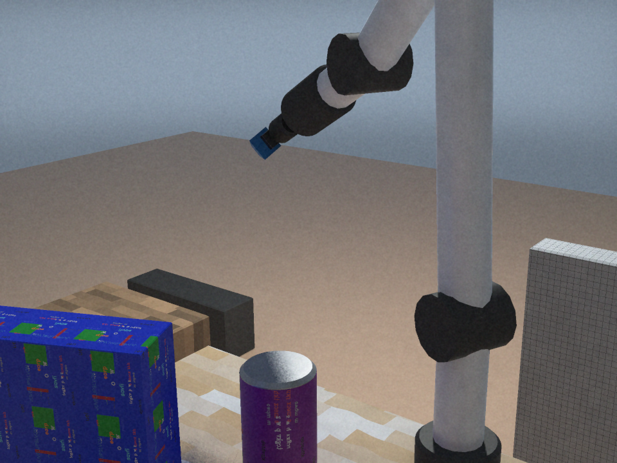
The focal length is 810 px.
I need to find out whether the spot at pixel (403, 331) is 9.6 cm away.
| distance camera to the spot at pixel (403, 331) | 303.3 cm |
